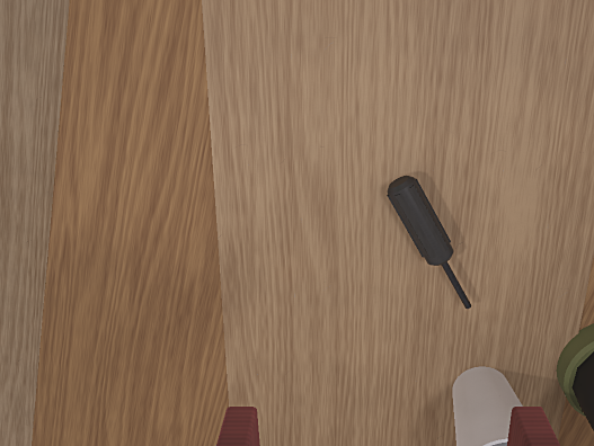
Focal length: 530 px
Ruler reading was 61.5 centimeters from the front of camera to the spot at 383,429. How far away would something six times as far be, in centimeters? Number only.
369
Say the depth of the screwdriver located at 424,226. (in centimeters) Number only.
48.5
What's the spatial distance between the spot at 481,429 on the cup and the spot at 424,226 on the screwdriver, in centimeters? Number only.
19.1
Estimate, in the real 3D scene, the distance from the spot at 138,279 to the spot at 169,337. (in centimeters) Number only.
7.5
